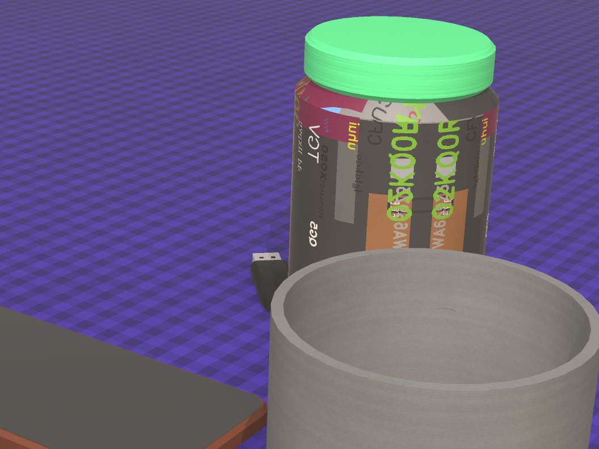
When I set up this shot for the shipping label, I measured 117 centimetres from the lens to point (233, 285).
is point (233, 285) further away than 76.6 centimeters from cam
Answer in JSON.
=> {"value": true}
